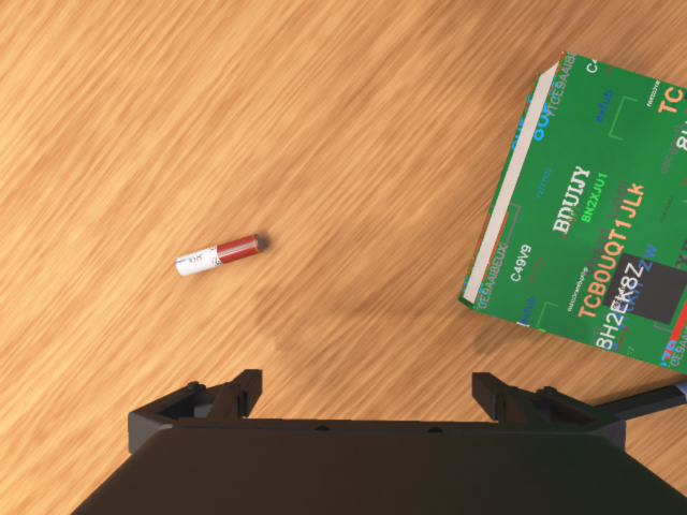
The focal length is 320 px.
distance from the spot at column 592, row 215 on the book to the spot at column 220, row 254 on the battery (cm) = 18
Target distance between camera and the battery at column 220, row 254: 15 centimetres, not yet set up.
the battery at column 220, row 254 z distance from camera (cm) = 16
